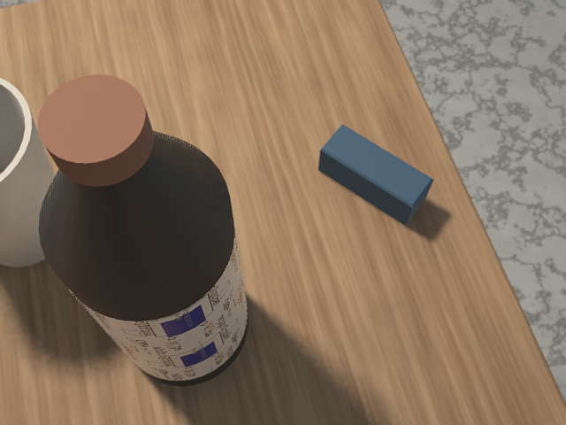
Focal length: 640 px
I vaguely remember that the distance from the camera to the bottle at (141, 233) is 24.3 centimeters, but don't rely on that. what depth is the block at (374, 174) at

36.8 centimeters

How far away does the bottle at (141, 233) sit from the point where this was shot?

20.2 centimeters

